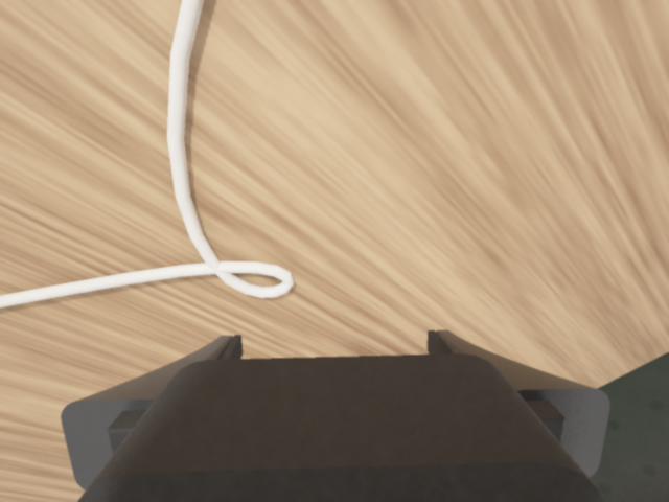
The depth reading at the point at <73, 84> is 11.7cm.
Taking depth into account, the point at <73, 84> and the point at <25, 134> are 2.8cm apart.
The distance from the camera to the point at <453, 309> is 20.6cm.
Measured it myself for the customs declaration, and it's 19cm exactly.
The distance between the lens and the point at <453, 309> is 19cm.
